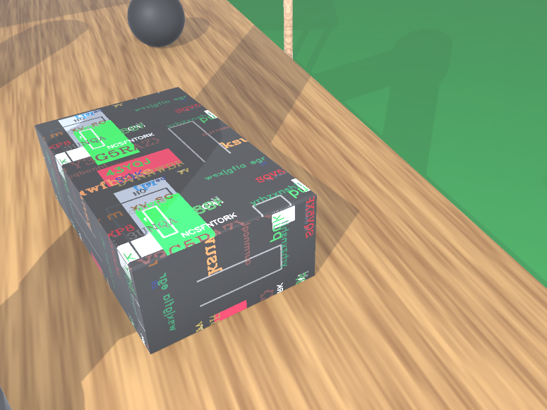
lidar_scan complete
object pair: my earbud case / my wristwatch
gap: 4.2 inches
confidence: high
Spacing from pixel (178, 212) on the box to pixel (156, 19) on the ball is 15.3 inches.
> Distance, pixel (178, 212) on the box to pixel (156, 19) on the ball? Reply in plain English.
In the real scene, pixel (178, 212) on the box and pixel (156, 19) on the ball are separated by 15.3 inches, point to point.
